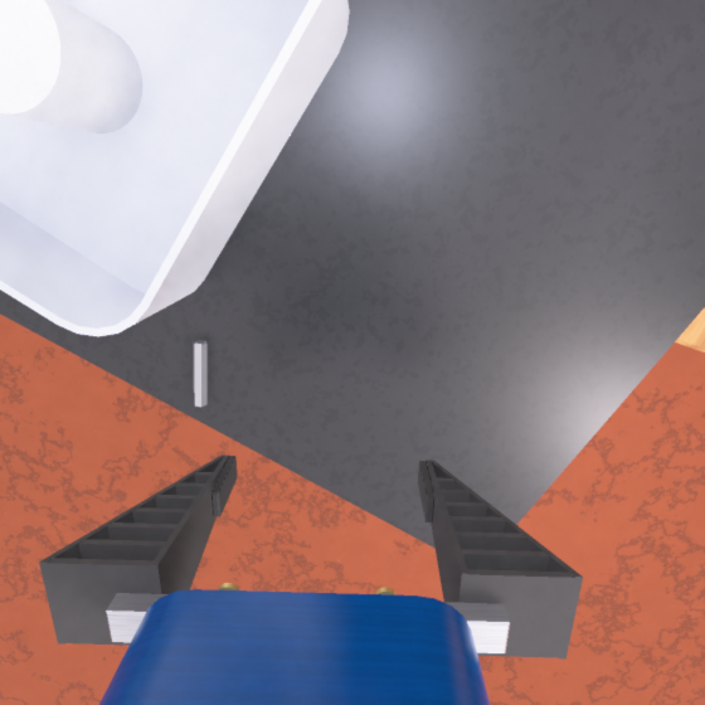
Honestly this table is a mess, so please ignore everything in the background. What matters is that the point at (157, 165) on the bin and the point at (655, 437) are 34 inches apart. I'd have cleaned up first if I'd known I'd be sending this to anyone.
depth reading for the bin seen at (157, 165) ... 6.1 inches.
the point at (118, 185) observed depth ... 6.2 inches.
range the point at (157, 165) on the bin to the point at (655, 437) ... 34 inches.
